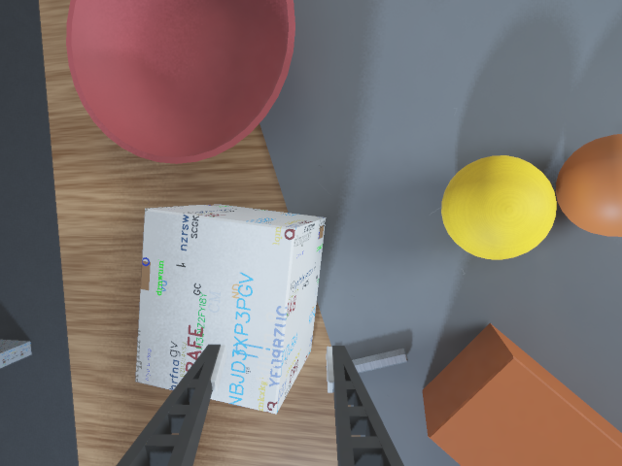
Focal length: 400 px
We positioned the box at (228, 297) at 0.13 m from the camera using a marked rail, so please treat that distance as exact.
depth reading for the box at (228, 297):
0.13 m
